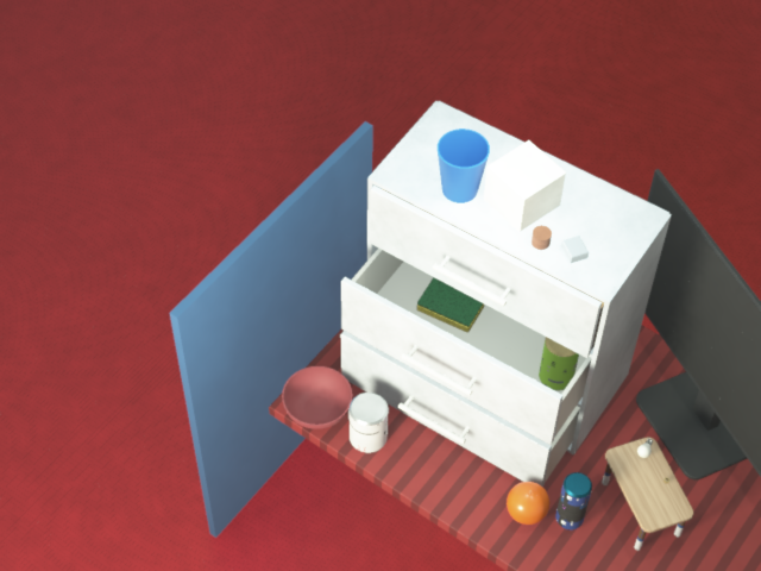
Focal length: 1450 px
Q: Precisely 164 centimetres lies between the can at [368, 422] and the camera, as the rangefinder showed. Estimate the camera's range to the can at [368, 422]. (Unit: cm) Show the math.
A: Distance from the camera: about 164.0 cm (from the question)
So the depth is 164.0 cm.
